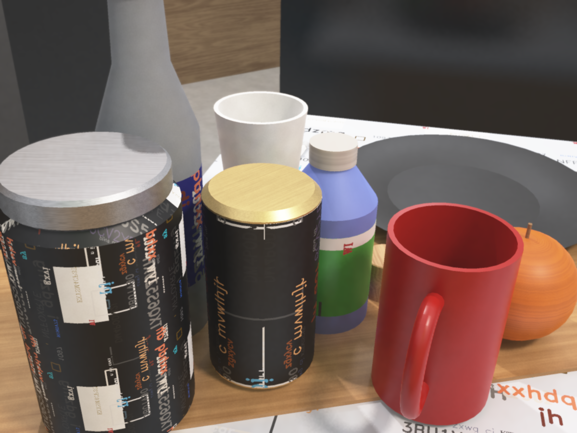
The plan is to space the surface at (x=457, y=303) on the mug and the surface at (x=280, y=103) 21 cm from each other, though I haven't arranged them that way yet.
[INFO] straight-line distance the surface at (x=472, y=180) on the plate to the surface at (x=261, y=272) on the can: 35.6 cm
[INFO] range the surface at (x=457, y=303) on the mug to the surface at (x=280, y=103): 26.9 cm
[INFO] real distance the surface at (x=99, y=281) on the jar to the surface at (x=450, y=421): 21 cm
